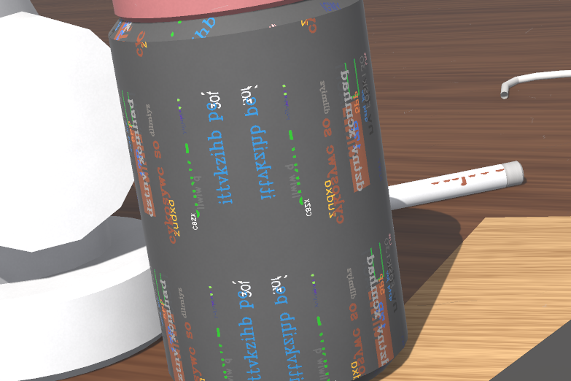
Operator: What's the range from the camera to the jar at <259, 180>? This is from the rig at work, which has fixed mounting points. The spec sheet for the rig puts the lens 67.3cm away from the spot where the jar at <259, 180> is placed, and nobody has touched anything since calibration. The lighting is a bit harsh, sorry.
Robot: 67.3cm.
